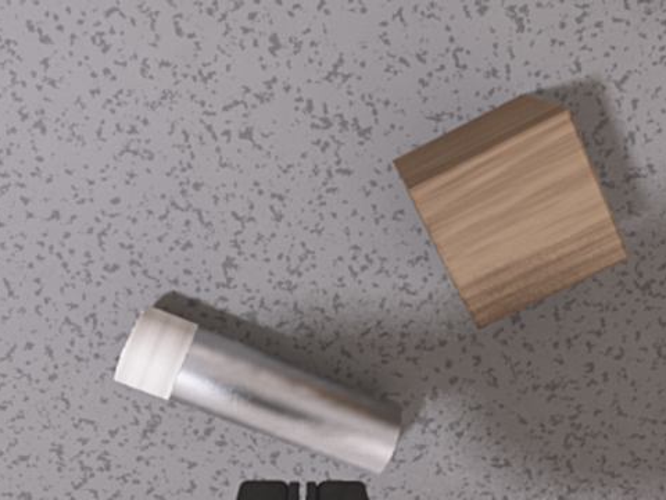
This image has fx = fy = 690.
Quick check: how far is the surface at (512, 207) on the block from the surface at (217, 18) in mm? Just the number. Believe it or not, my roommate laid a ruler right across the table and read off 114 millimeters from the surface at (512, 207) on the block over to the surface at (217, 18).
114

